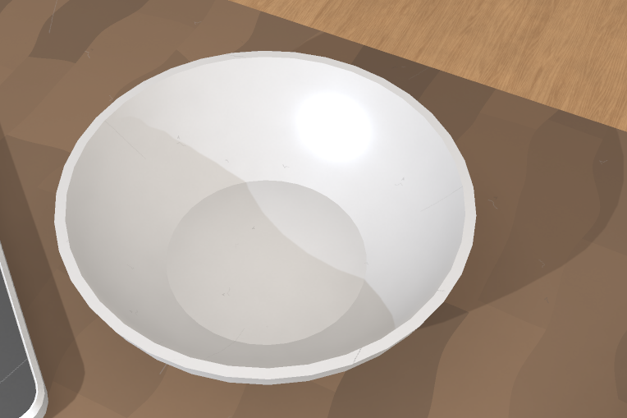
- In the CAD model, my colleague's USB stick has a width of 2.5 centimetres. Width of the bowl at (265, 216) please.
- It's about 11.7 centimetres across.
